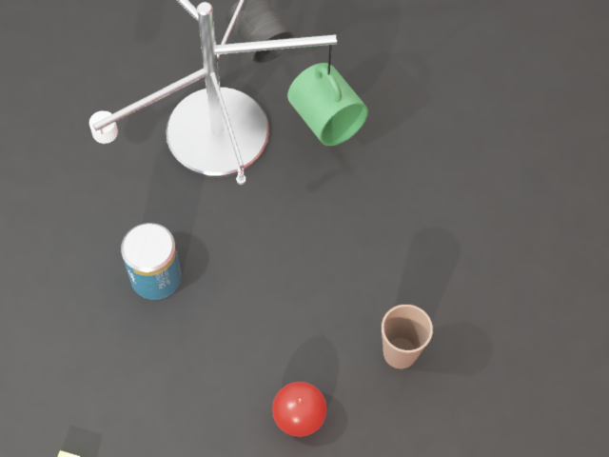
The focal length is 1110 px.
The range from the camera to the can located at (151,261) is 1.5 m.
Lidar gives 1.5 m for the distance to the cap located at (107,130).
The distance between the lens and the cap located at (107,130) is 1.5 m.
